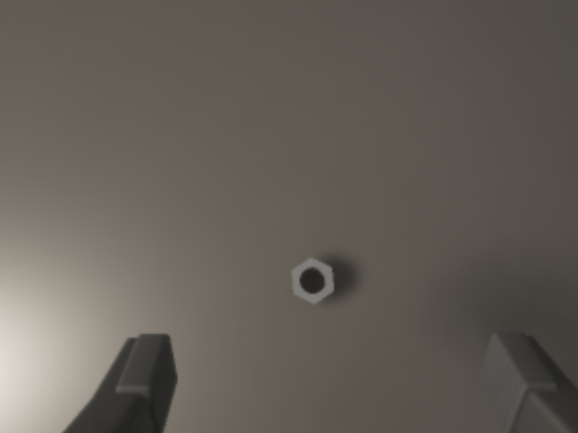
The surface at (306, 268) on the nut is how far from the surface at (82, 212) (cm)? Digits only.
10.2
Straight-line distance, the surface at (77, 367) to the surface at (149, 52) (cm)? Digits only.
14.5
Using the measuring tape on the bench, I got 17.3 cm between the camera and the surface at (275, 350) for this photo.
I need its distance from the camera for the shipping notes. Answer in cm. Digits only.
17.3
